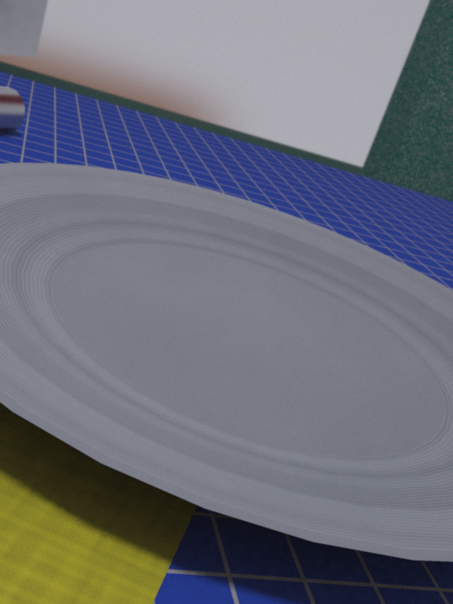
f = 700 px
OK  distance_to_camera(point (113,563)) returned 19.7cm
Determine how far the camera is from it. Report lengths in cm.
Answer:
19.7cm
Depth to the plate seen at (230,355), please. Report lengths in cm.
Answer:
32.6cm
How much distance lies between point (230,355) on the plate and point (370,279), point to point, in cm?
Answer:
17.8cm
